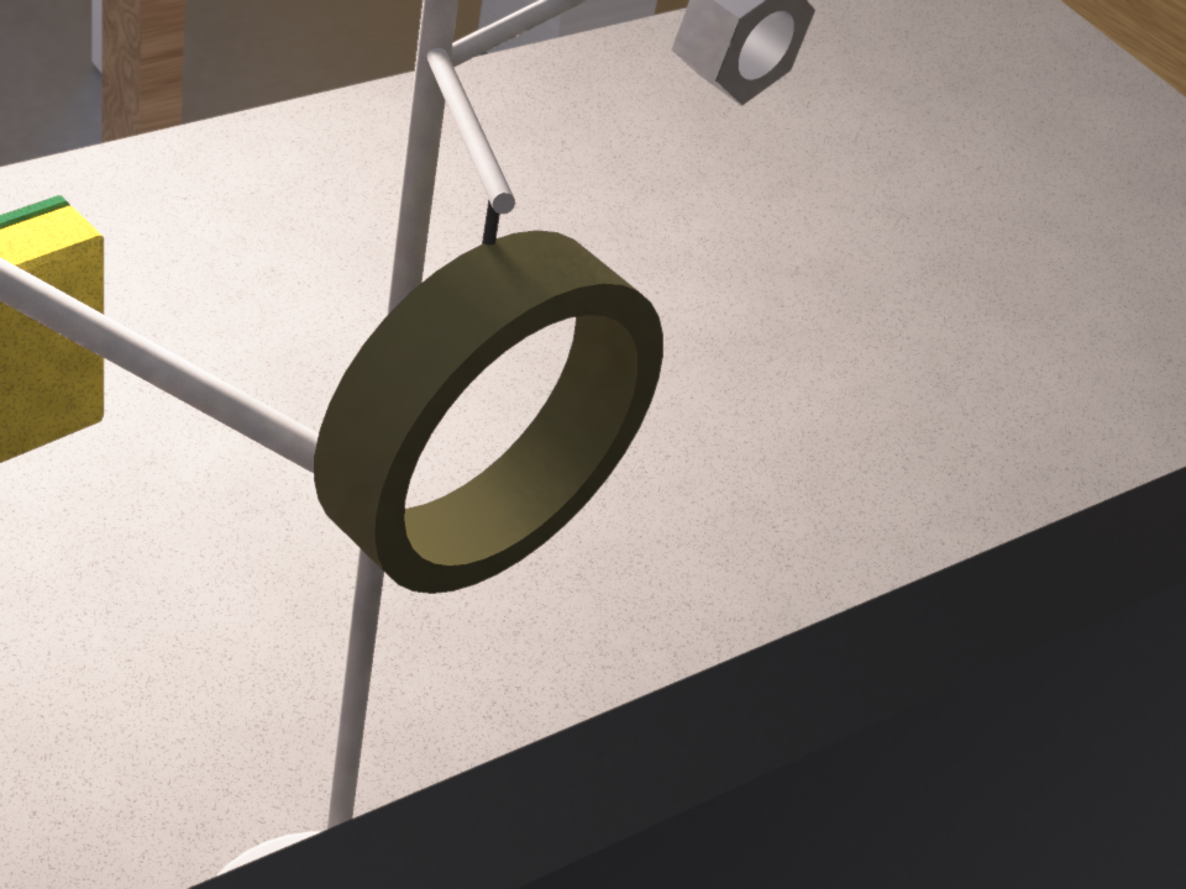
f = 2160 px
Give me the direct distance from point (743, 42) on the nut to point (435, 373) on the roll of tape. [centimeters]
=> 22.5
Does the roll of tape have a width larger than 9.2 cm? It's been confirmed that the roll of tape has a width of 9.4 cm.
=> yes
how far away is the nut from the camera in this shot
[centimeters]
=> 69.7
